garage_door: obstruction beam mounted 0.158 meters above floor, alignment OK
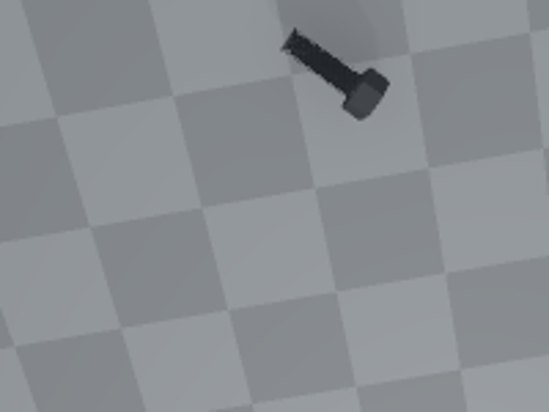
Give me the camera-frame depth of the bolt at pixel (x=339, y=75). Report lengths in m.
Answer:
approx. 0.191 meters
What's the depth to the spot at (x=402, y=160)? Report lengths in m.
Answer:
approx. 0.202 meters
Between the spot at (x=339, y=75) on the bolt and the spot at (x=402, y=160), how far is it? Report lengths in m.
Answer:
approx. 0.026 meters
